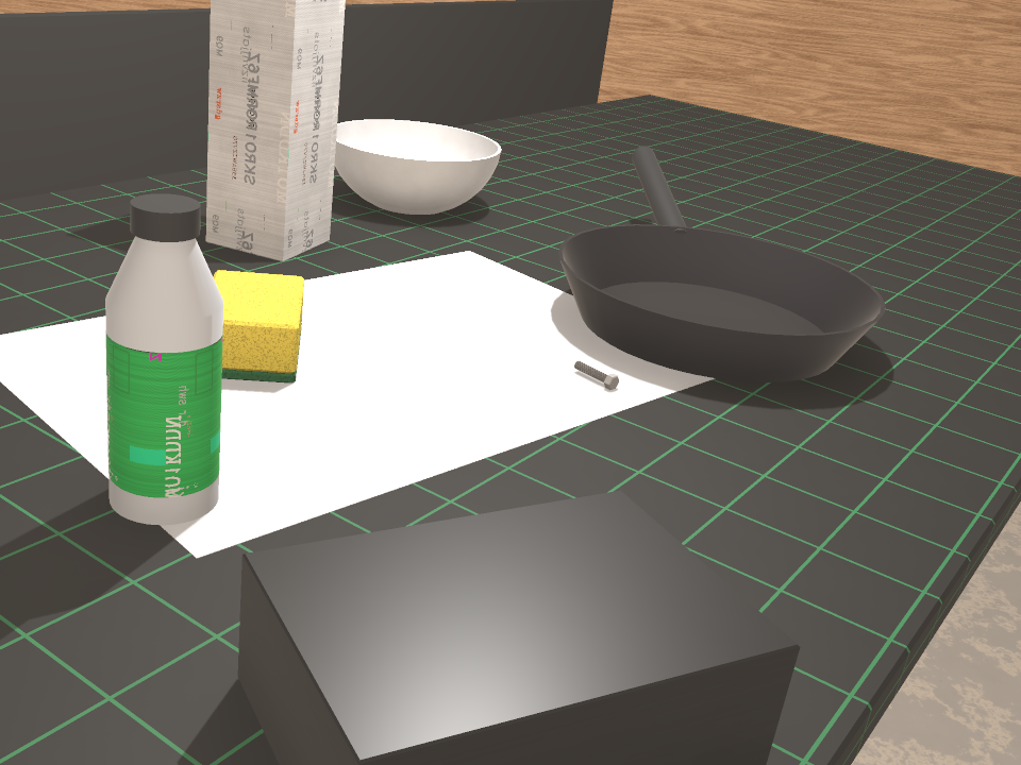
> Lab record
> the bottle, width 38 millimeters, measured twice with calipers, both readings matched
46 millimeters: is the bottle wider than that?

No

